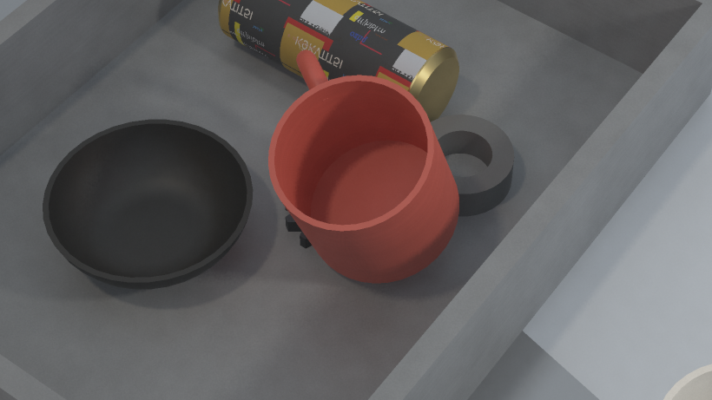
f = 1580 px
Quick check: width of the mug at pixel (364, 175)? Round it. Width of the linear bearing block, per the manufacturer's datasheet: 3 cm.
10 cm.
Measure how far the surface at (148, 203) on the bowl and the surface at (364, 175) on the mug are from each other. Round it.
12 cm.
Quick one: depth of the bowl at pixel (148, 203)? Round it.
83 cm.
